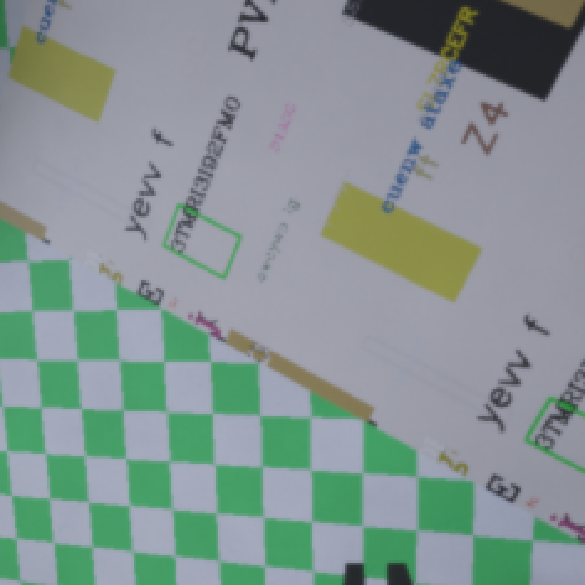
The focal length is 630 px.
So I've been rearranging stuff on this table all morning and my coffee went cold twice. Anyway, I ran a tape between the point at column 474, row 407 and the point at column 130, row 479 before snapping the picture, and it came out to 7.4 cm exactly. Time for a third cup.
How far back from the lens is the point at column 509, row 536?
about 10.4 cm

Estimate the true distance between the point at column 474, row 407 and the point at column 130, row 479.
7.4 cm

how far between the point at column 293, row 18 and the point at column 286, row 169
about 2.5 cm

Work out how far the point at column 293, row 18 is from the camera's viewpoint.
about 12.2 cm

